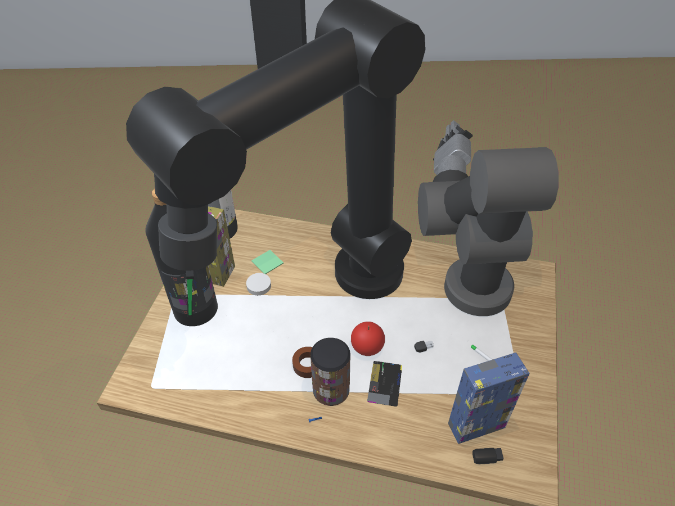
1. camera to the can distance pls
I'd say 0.952 metres.
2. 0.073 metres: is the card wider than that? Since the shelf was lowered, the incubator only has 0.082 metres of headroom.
no
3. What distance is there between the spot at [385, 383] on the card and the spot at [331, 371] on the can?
Looks like 0.158 metres.
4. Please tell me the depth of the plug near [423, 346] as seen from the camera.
The depth is 1.11 metres.
